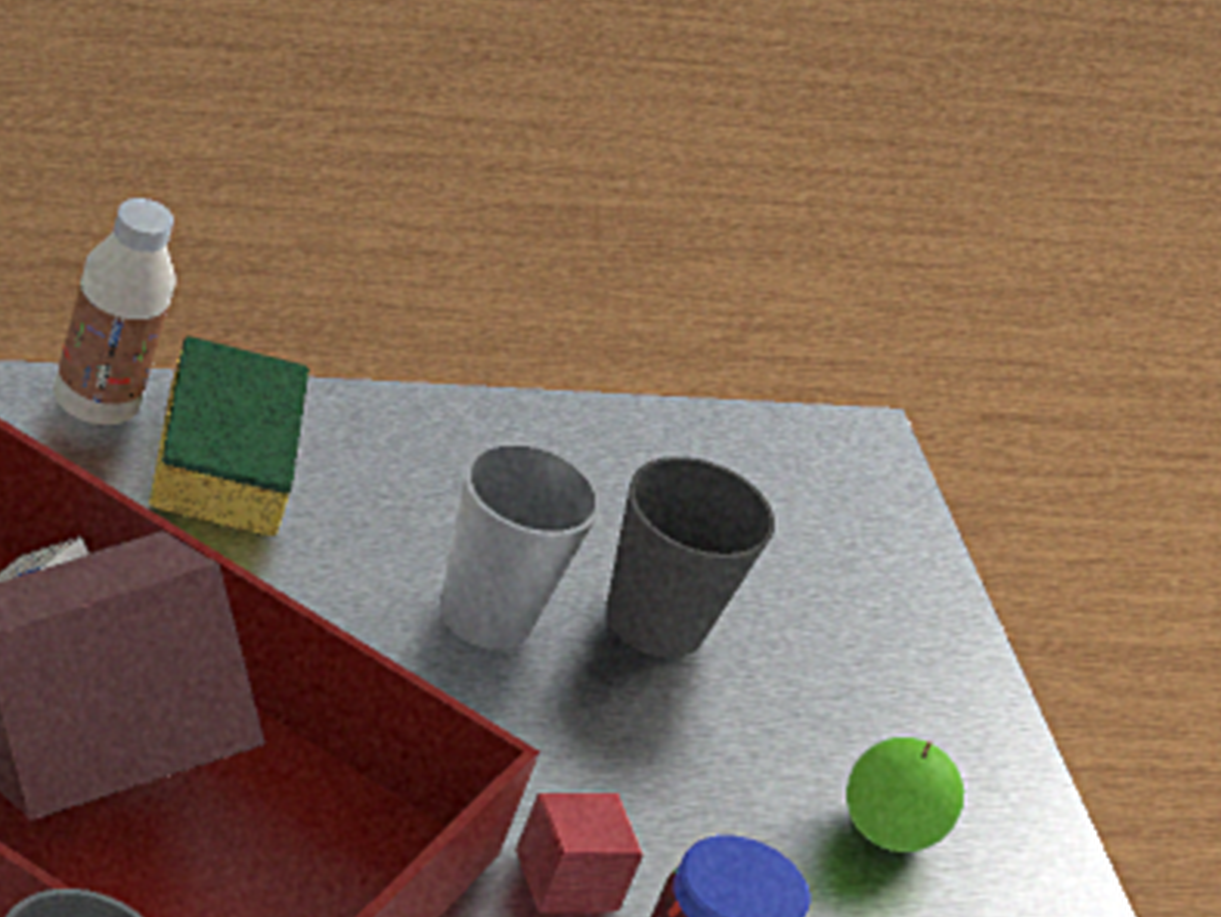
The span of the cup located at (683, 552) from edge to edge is 7cm.
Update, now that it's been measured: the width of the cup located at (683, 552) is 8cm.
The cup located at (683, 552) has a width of 8cm.
